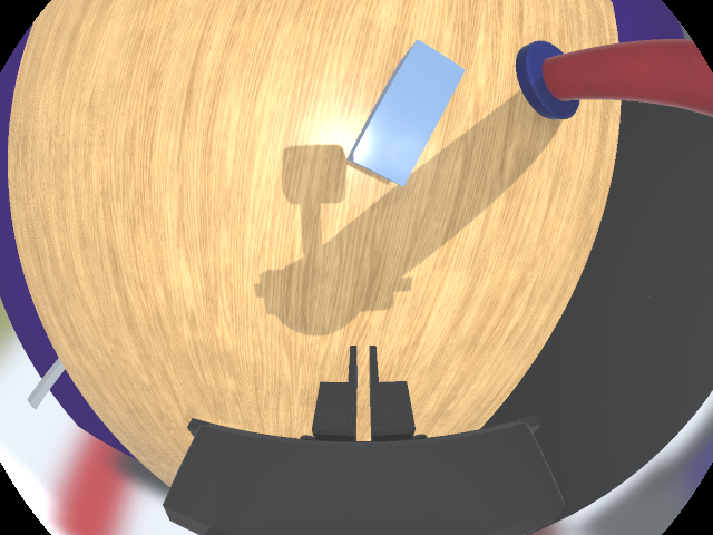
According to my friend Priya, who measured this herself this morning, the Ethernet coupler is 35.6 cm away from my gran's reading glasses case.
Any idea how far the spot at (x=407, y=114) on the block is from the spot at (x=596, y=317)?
54.5 cm

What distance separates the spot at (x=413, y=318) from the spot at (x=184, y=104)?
31.6 cm

